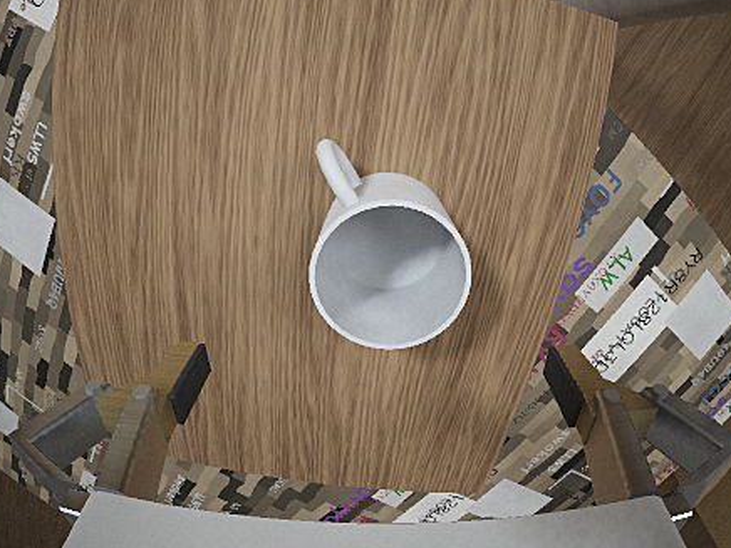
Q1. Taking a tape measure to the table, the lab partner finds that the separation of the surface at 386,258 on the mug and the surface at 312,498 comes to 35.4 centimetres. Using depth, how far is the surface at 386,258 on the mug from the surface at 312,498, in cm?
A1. 35.4 centimetres

